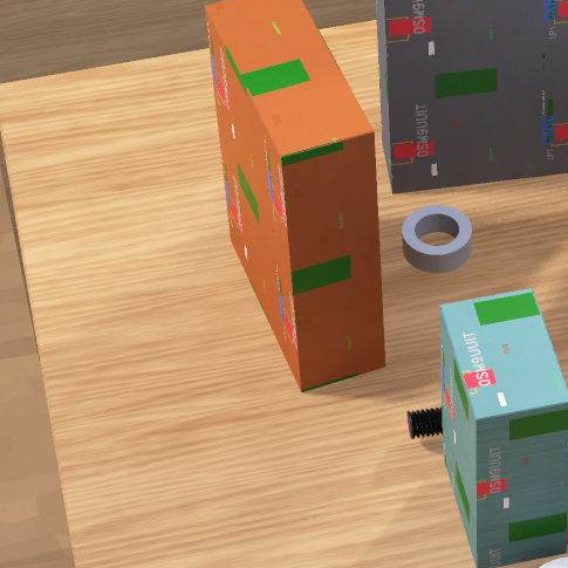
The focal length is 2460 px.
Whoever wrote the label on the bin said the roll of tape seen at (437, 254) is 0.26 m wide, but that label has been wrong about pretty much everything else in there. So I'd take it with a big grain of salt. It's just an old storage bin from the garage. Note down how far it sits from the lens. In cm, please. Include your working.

Actual size: about 4.8 cm
Edge pixels: (403, 238), (471, 238)
Size in the image = 471 - 403 = 68 px
Depth = focal length * actual size / size in the image = 2460 * 4.8 / 68 = 173.6 cm
